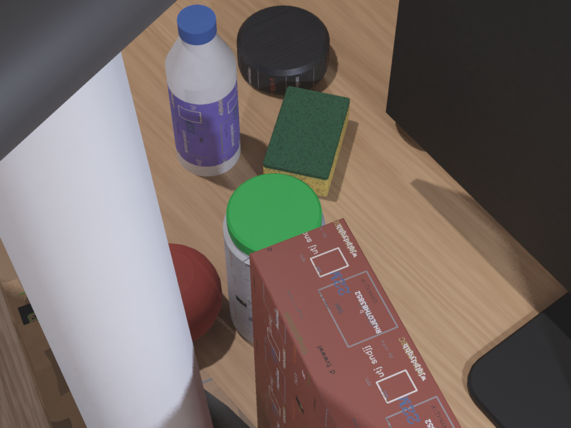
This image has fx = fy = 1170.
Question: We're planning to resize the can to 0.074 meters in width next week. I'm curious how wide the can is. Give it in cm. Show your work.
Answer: Distance from the camera ≈ 105.6 cm
Edge pixels: (237, 47), (328, 52)
Size in pixels = √((328 - 237)² + (52 - 47)²) = 91 px
Real size = distance from the camera × size in pixels / focal length = 105.6 × 91 / 1170 = 8.2 cm
